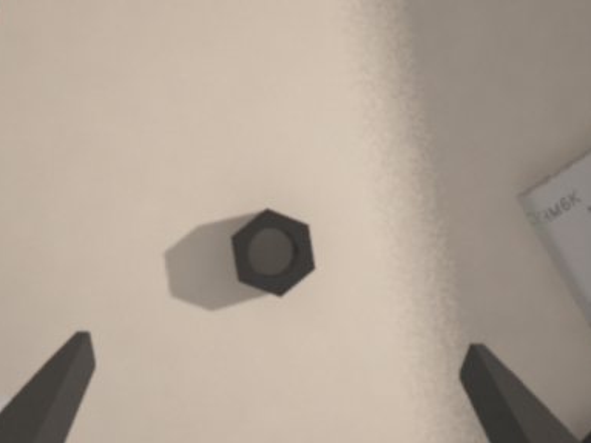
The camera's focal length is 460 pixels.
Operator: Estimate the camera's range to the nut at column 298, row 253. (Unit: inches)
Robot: 9 inches
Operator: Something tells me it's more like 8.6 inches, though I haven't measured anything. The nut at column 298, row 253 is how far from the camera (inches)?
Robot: 9 inches
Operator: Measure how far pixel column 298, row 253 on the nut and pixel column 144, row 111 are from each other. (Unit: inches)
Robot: 4.2 inches
